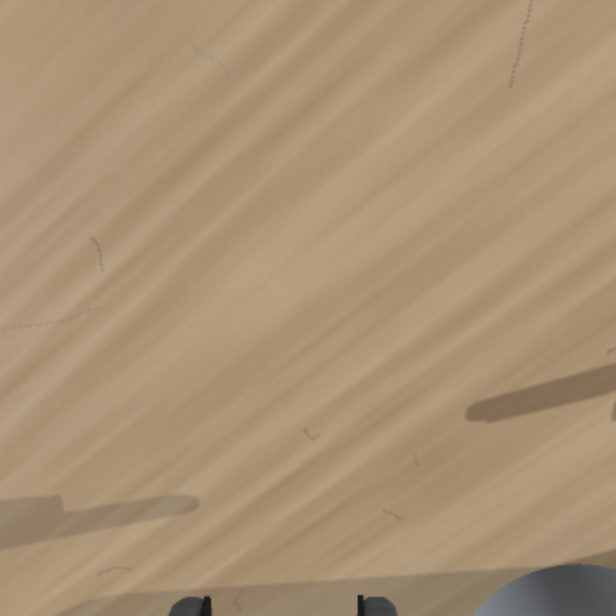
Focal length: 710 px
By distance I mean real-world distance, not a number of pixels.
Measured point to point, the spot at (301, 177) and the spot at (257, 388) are 46 mm apart.
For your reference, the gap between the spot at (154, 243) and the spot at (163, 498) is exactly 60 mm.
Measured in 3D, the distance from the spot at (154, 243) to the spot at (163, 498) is 60 mm.
